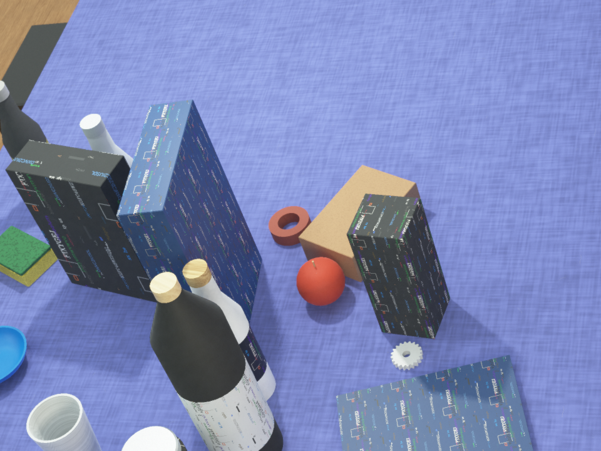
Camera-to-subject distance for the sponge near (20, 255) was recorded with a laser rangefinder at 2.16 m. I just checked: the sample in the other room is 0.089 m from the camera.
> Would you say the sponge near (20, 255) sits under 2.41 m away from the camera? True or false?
true
